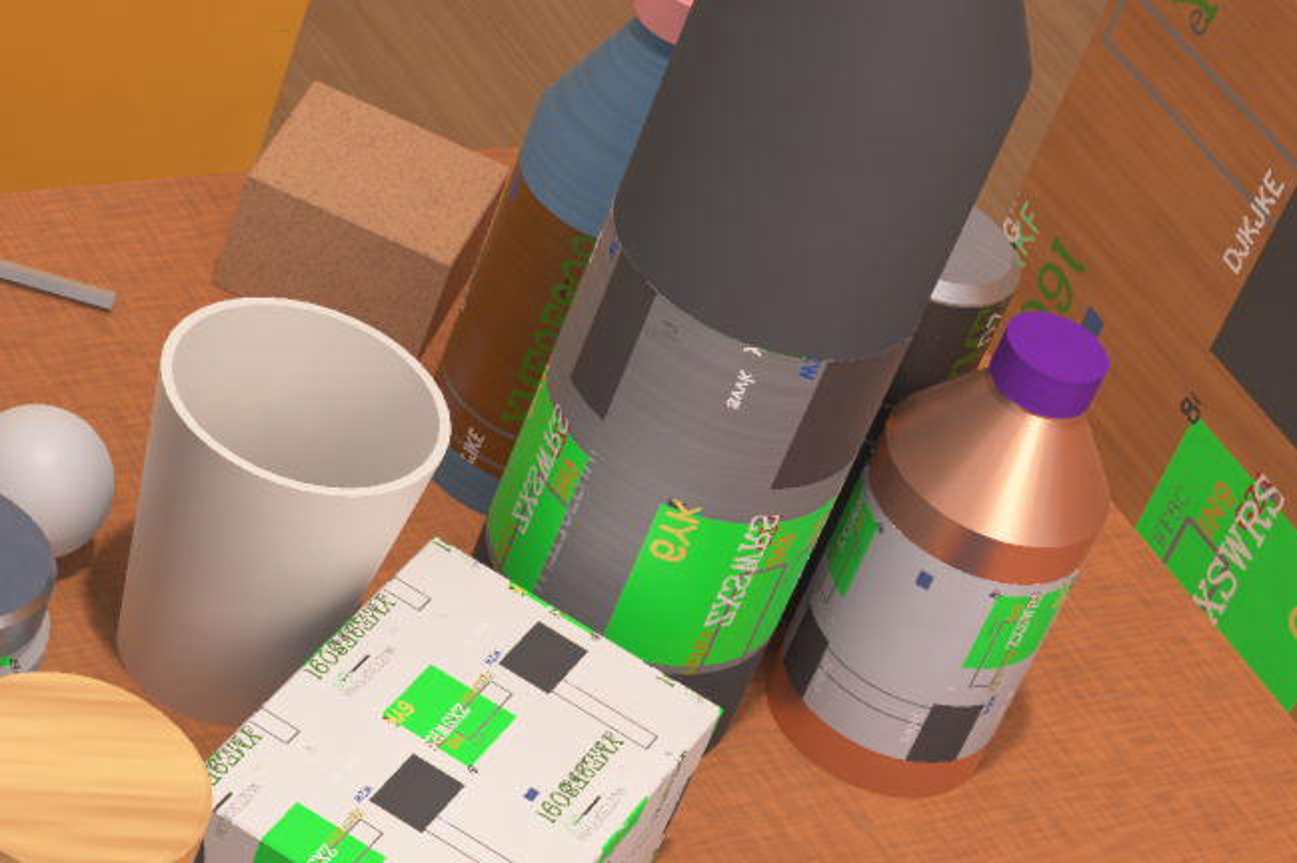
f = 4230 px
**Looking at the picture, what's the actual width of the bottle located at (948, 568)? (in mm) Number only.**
66

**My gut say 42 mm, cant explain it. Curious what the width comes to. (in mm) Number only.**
66

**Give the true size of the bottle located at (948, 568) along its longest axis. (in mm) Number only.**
151

